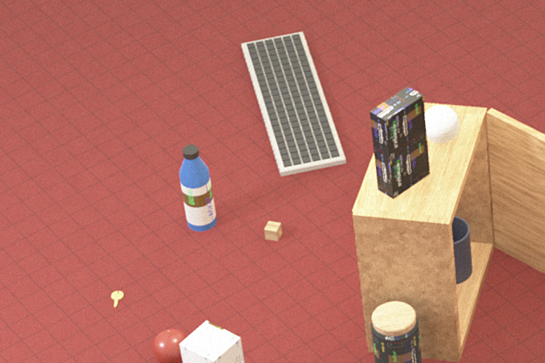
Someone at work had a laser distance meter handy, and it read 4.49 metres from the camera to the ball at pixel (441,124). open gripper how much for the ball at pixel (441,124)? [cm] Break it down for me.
Depth ~ 449.0 cm (as stated)
Opposite edges: (426, 125), (459, 123)
Span in pixels = sqrt((459 - 426)**2 + (125 - 123)**2) = 33 px
Focal length ~ 2580 px
True span = depth * span in pixels / focal length = 449.0 * 33 / 2580 = 5.7 cm
